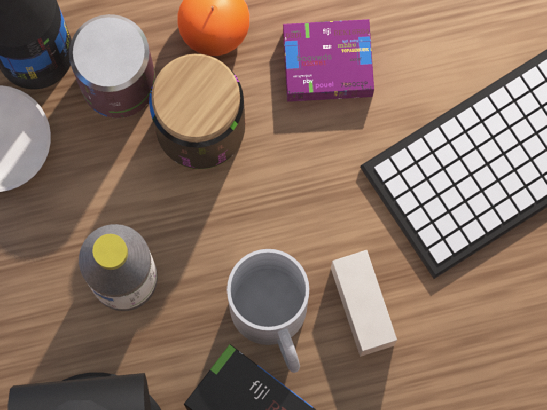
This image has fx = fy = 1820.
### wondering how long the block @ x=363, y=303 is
~0.09m.

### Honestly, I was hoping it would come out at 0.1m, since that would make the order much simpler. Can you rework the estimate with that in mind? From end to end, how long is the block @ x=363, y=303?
~0.09m.

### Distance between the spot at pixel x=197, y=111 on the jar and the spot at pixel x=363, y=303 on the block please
~0.24m.

